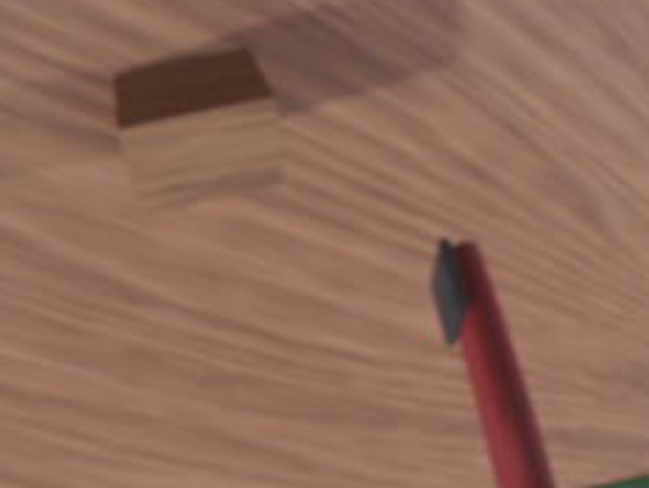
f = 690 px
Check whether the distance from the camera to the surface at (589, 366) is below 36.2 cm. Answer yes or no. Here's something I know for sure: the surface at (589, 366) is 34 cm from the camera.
yes
